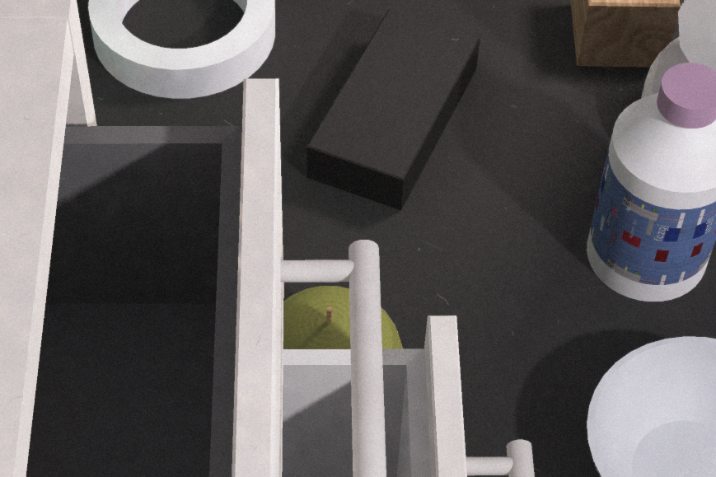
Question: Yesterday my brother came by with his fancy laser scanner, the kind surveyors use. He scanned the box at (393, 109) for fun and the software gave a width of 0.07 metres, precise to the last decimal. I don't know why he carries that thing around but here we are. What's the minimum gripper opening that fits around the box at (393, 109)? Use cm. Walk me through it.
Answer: True size ~ 7.0 cm (as stated)
Answer: 7.0 cm
